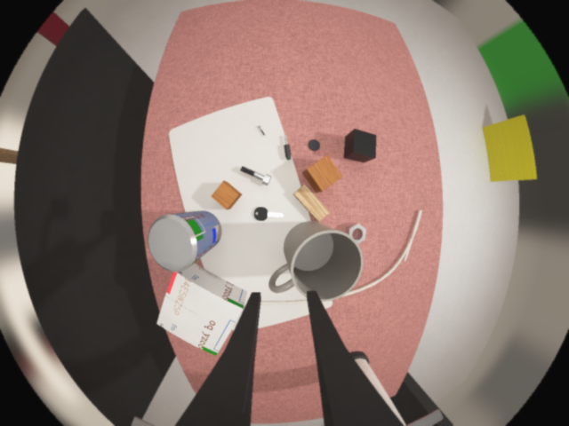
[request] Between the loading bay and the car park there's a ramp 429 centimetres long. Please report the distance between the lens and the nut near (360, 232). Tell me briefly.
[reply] Estimated at 31.8 centimetres.
